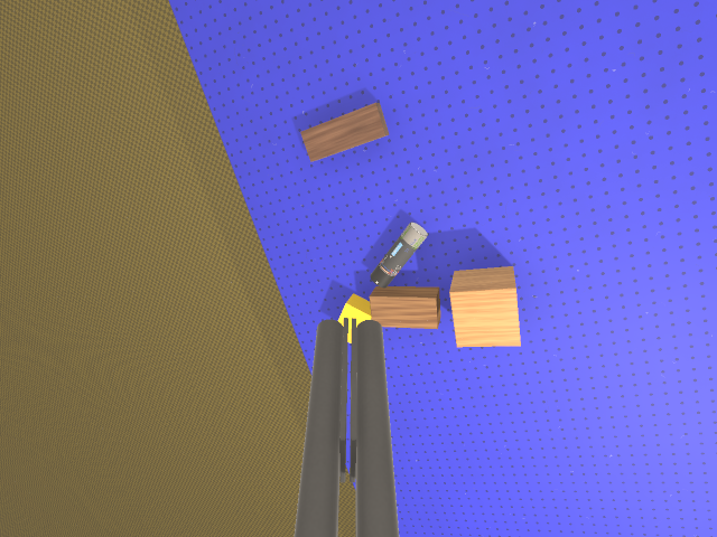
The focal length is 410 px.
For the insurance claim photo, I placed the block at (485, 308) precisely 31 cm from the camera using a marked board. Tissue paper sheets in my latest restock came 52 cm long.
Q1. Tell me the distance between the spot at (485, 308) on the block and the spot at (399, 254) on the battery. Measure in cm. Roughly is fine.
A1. 8 cm.

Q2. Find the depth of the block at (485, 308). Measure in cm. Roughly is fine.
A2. 31 cm.

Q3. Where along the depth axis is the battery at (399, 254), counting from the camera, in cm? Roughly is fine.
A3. 35 cm.

